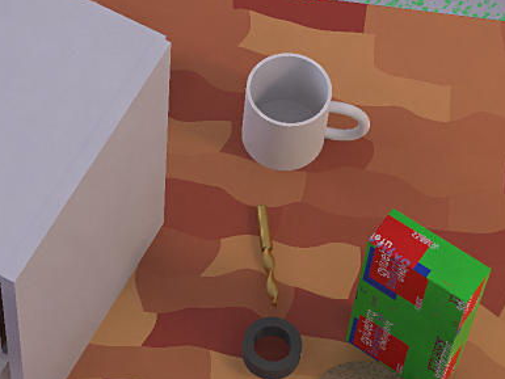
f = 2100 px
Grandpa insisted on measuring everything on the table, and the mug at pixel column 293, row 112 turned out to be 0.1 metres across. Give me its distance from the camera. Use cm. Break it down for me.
Actual span ≈ 10.0 cm (as stated)
Edge pixels: (241, 134), (331, 88)
Span in pixels = √((331 - 241)² + (134 - 88)²) = 101 px
Depth = focal length · actual span / span in pixels = 2100 · 10.0 / 101 = 207.9 cm
